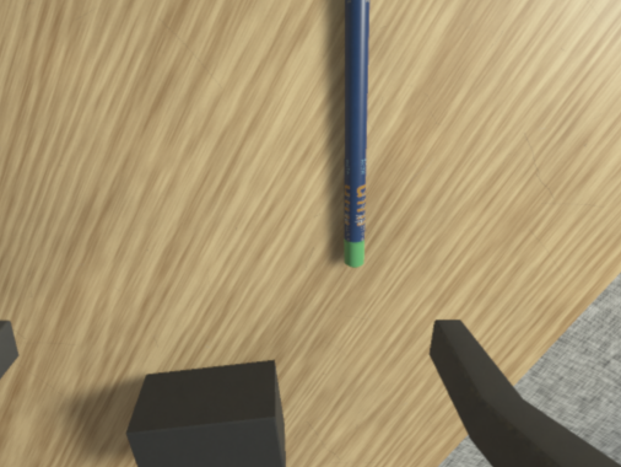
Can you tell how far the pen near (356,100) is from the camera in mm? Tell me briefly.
The distance from the camera to the pen near (356,100) is 197mm.
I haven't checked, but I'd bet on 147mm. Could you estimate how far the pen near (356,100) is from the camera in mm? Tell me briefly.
Along the camera's viewing axis, the pen near (356,100) is 197mm out.
